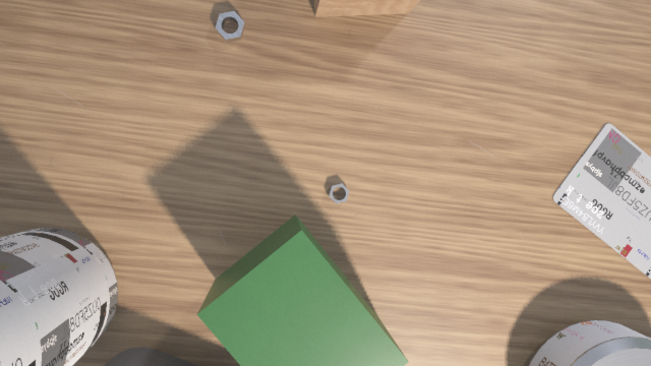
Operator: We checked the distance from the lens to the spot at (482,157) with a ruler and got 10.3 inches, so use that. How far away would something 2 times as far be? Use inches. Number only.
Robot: 20.6
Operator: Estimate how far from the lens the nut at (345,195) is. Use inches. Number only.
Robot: 9.8
